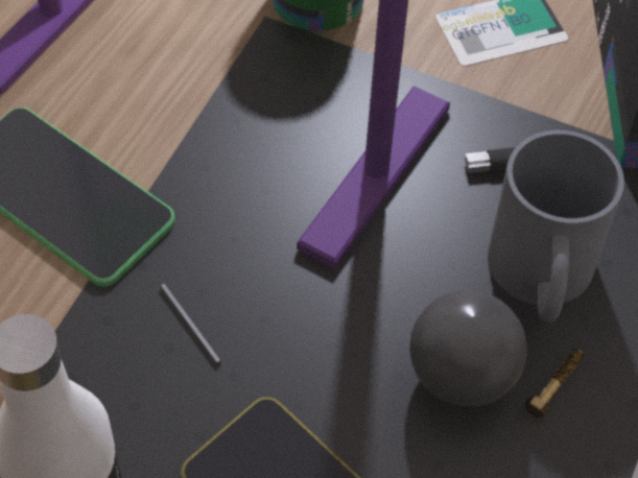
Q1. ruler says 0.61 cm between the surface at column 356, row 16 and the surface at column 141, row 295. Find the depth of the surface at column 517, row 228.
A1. about 84.1 cm

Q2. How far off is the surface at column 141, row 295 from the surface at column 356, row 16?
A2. 0.61 cm can't be right. It looks like about 28.4 cm.

